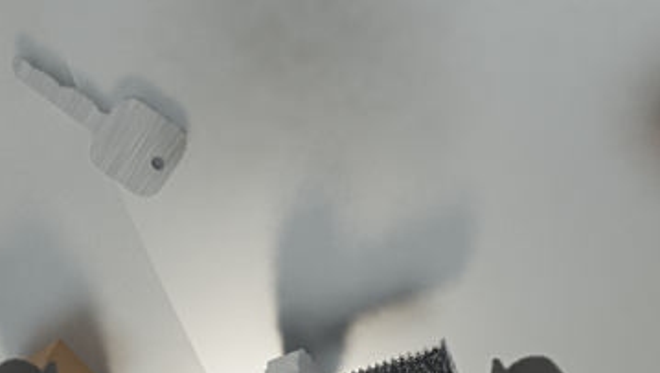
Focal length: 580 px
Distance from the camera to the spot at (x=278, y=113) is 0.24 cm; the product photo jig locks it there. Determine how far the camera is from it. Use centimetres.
0.24 cm can't be right. It looks like about 15.9 cm.
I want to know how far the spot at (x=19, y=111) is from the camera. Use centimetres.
~15.4 cm.
